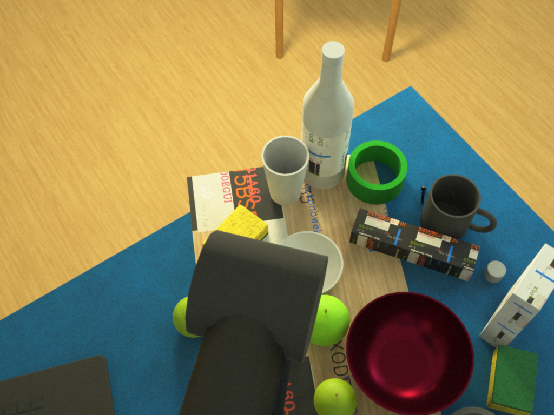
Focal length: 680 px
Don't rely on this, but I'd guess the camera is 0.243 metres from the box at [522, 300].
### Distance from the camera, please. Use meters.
Roughly 0.864 metres.

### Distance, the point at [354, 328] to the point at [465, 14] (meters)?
Roughly 1.885 metres.

